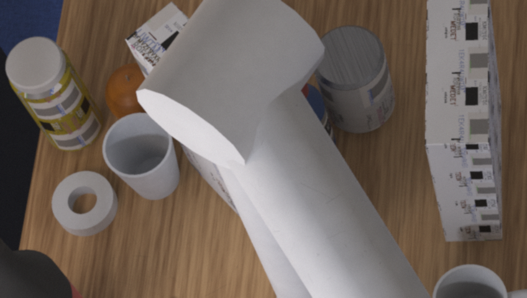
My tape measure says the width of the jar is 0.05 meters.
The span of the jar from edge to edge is 0.05 meters.
